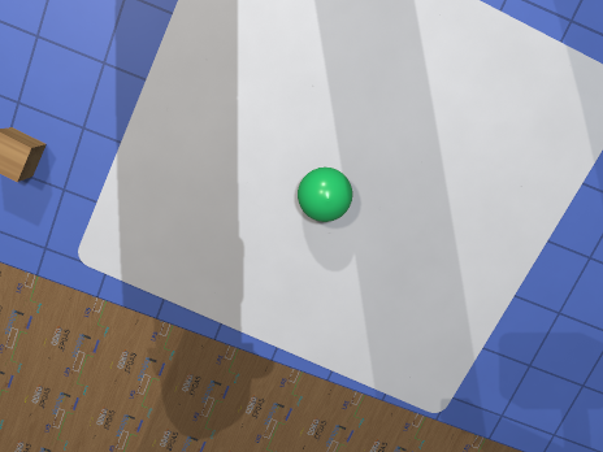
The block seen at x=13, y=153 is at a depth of 40 cm.
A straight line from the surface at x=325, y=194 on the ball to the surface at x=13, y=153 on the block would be 24 cm long.
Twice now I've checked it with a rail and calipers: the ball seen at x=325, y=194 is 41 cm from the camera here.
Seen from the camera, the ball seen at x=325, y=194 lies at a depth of 41 cm.
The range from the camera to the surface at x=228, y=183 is 45 cm.
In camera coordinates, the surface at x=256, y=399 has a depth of 137 cm.
